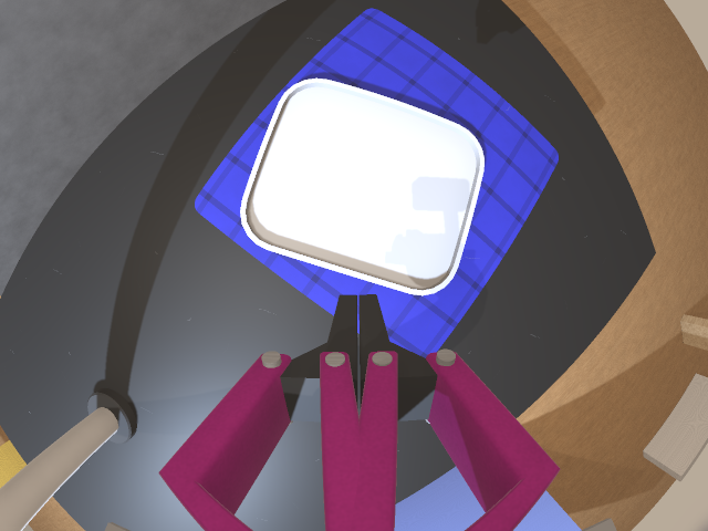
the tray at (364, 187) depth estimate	13.8 inches
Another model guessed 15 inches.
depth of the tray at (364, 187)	13.8 inches
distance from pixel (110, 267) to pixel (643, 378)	102.7 inches
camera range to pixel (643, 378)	53.6 inches
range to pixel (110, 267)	13.2 inches
